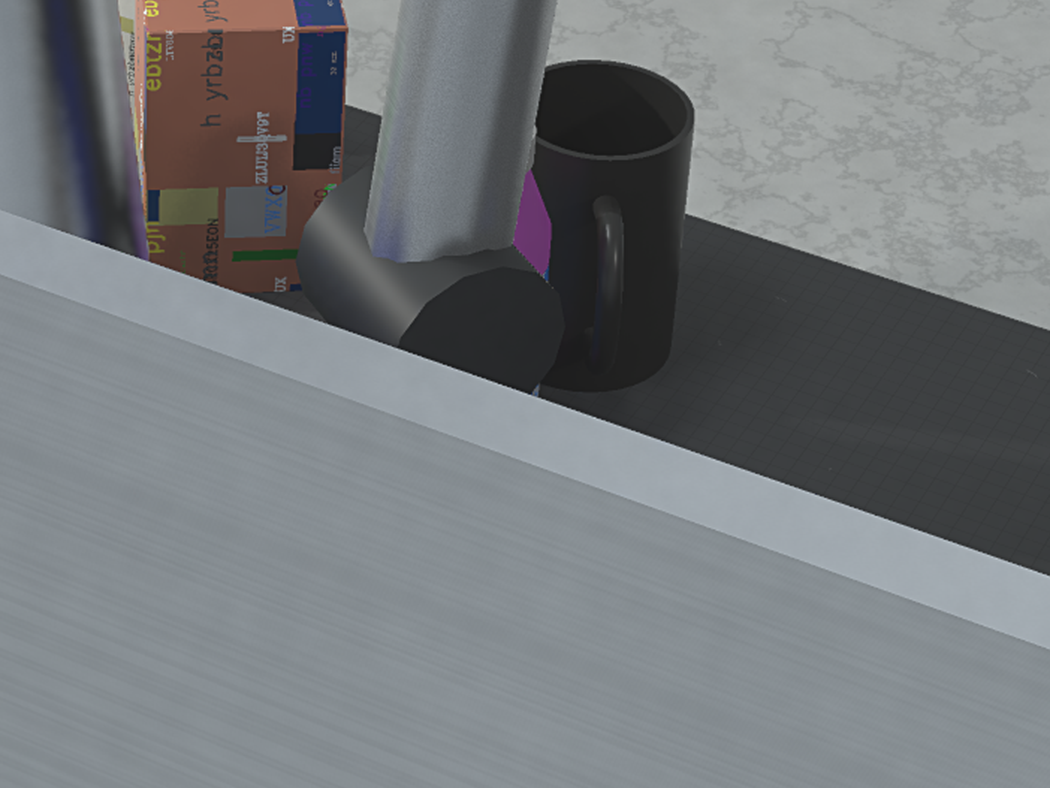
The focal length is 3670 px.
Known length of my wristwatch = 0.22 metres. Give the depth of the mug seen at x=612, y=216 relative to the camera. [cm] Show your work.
Real size: about 12.9 cm
Opposite edges: (587, 391), (621, 64)
Apparent size = sqrt((621 - 587)^2 + (391 - 64)^2) = 329 px
Depth = focal length * real size / apparent size = 3670 * 12.9 / 329 = 143.9 cm
